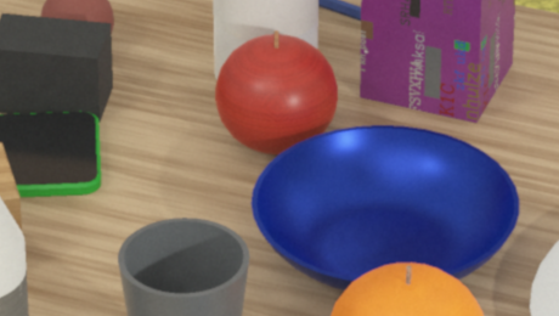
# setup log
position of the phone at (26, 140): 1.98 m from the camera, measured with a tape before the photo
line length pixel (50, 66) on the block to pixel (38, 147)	0.05 m.
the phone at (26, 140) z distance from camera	1.98 m.
